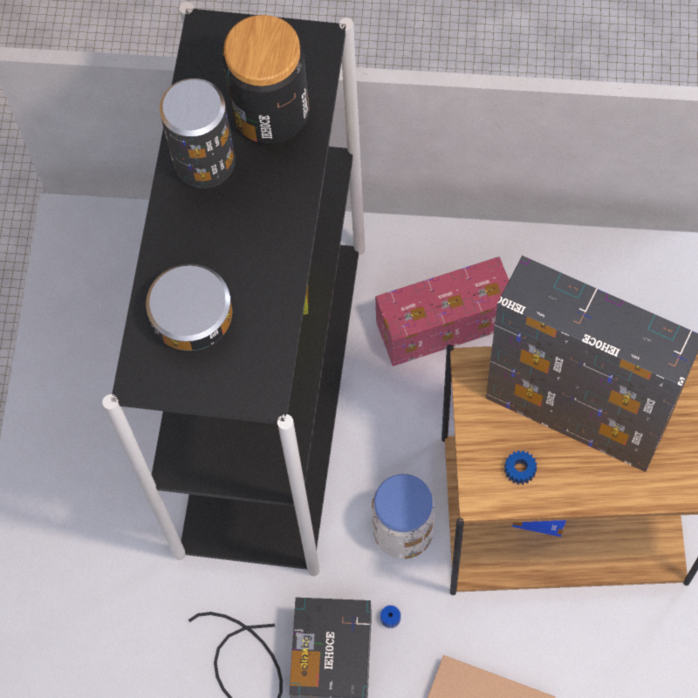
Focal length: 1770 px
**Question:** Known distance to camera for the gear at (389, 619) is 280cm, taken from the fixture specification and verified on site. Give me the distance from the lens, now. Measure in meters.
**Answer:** 2.8 m

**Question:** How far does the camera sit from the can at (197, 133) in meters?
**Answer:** 2.17 m

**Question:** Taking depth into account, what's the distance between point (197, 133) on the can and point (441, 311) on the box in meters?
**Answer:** 0.82 m

